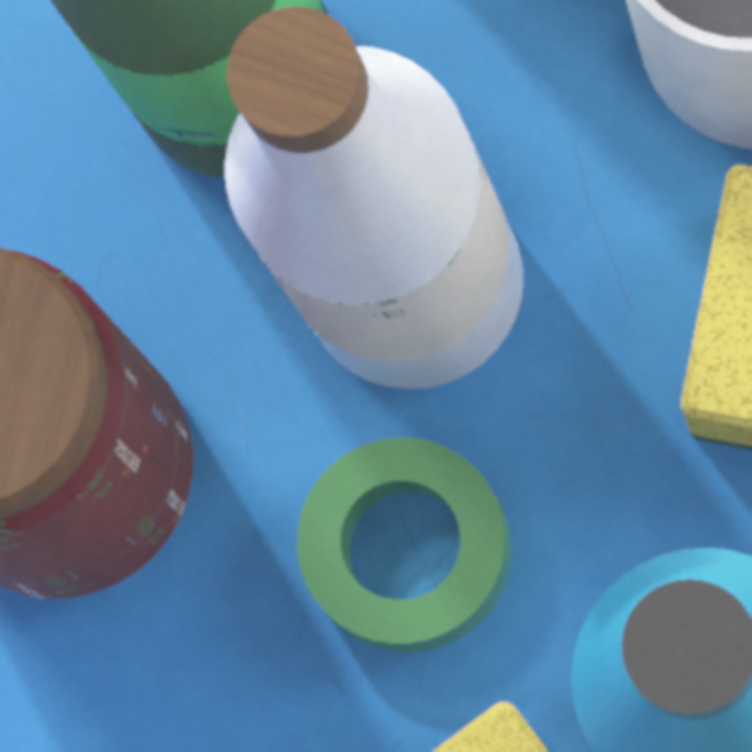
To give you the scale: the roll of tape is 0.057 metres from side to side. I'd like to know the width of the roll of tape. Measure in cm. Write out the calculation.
Actual size = 5.7 cm (as stated)
No estimate is needed, so the answer is 5.7 cm.
